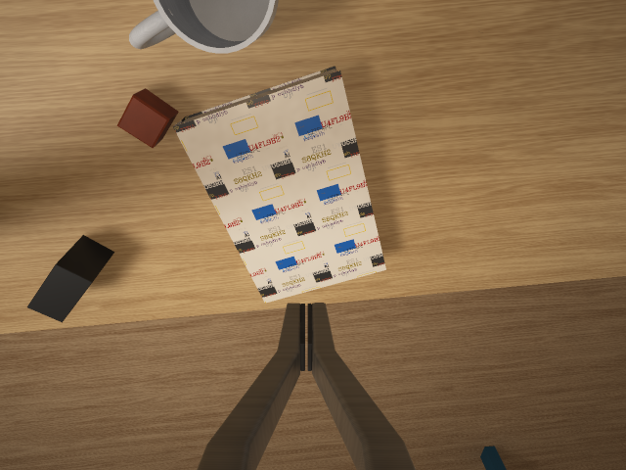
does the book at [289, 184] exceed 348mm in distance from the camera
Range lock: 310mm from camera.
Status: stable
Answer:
No.
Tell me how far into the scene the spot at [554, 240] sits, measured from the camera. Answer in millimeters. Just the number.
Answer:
407
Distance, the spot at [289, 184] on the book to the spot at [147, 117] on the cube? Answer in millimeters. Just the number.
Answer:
127
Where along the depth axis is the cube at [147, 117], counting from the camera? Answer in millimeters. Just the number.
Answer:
272
